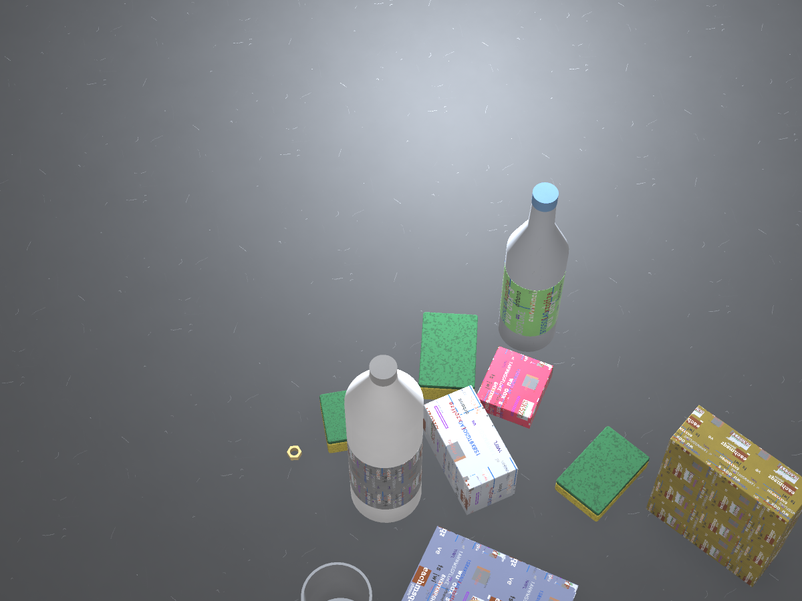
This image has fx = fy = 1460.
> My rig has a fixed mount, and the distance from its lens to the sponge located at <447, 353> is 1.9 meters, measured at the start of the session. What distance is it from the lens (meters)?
1.9
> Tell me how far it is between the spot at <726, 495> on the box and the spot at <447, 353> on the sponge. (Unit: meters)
0.42
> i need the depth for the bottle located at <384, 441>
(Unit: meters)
1.62
